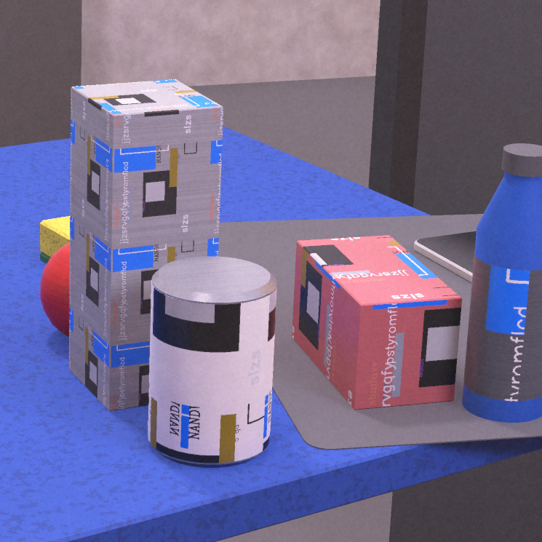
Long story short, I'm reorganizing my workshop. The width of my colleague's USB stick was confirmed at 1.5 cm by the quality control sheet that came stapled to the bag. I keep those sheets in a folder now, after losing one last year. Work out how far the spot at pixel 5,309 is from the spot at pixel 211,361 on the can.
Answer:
30 cm
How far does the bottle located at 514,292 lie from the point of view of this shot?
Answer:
114 cm
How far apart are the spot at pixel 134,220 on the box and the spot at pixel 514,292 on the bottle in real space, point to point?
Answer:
24 cm
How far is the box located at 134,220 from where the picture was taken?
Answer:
113 cm
